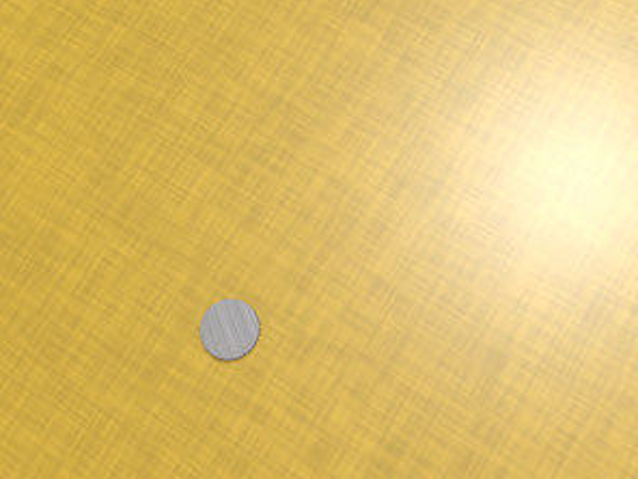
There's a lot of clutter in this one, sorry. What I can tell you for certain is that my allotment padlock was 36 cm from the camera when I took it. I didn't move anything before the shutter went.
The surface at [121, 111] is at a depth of 33.3 cm.
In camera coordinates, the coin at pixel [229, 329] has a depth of 30.6 cm.
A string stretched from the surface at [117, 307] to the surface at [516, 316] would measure 13.4 cm.
